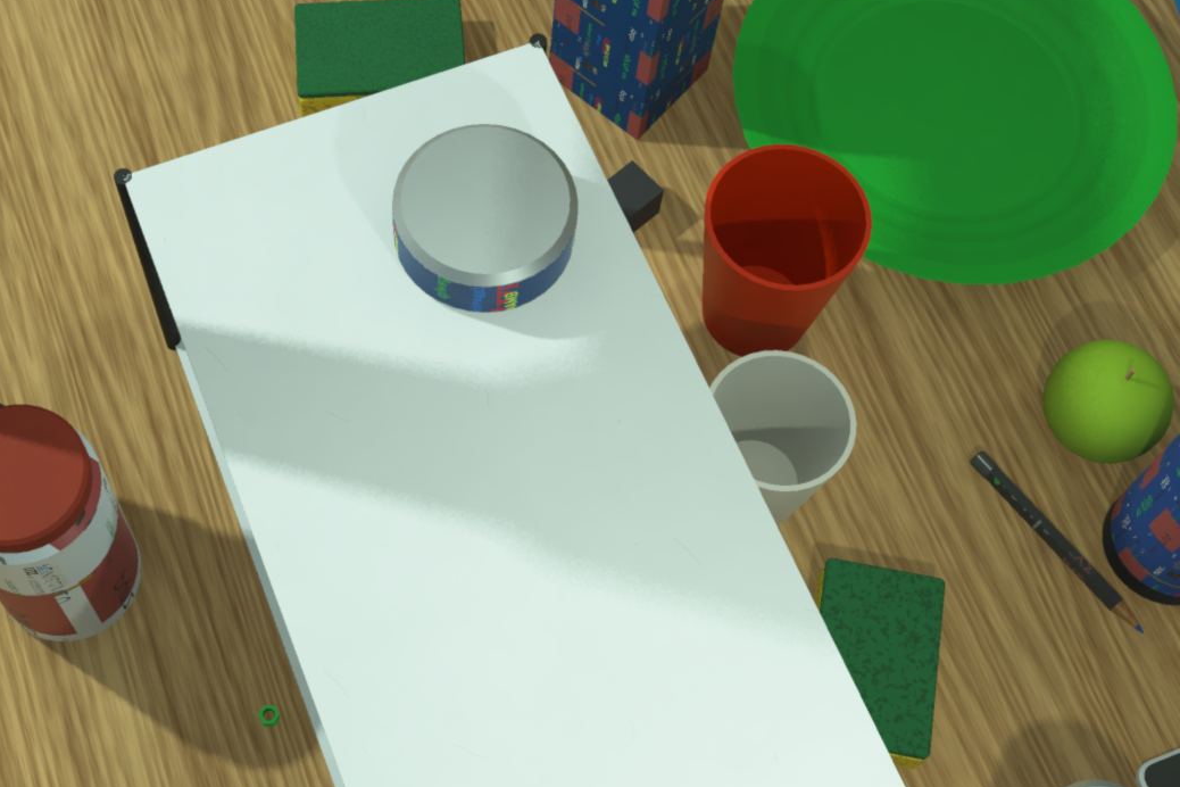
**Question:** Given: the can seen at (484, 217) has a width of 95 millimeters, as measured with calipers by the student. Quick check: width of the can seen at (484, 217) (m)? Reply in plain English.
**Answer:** 0.095 m

